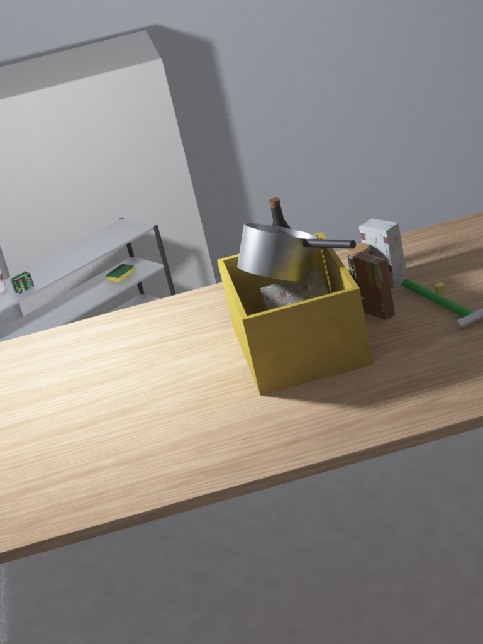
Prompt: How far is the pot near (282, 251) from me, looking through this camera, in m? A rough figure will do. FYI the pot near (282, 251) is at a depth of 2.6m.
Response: 2.6m from the camera.

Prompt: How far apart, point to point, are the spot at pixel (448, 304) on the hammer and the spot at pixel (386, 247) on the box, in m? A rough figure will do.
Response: I get 0.2m.

